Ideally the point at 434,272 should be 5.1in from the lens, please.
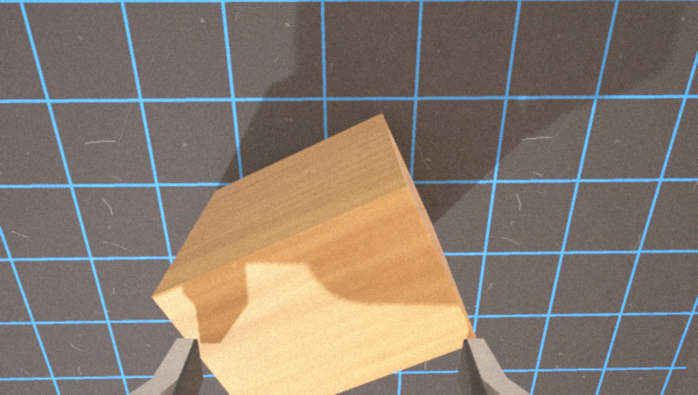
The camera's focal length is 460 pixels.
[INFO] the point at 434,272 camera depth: 5.5in
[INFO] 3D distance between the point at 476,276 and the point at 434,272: 4.3in
